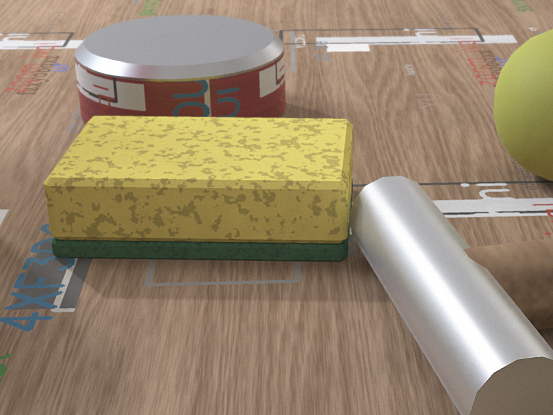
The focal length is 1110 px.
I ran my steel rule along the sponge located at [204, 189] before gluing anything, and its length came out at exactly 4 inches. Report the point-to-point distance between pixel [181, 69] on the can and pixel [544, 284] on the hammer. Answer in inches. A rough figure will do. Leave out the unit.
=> 8
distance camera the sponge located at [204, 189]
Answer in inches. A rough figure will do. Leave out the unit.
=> 14
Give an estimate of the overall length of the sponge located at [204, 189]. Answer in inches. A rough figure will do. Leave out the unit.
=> 4
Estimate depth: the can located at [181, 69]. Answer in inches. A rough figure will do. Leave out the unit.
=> 18
